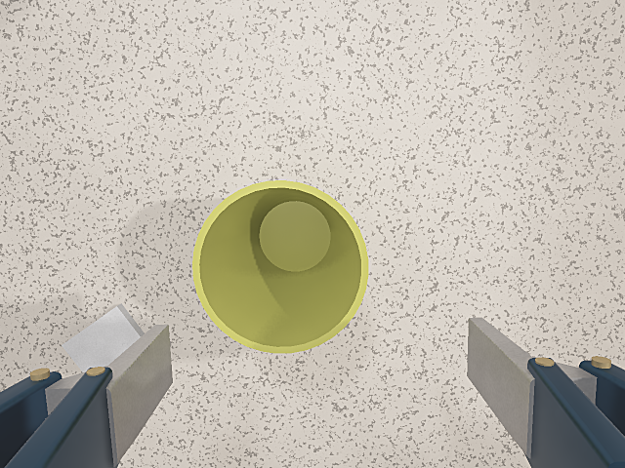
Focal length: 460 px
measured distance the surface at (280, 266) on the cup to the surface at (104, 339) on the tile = 126 millimetres
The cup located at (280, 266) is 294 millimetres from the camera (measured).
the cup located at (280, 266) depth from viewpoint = 294 millimetres
